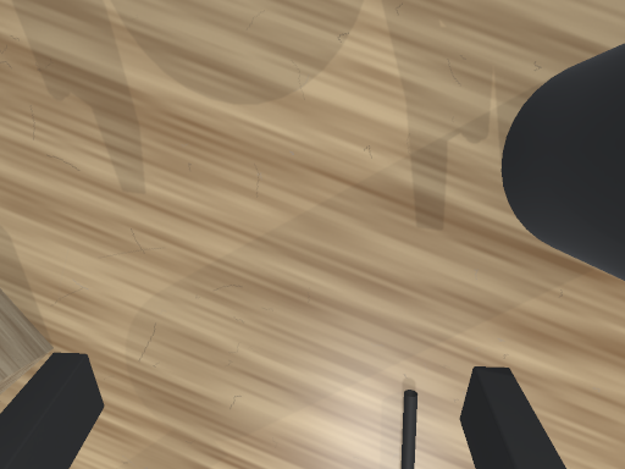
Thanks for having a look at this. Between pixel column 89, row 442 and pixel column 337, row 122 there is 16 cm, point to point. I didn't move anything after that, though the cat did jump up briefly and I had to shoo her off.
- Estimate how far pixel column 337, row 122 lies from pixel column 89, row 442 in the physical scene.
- 16 cm
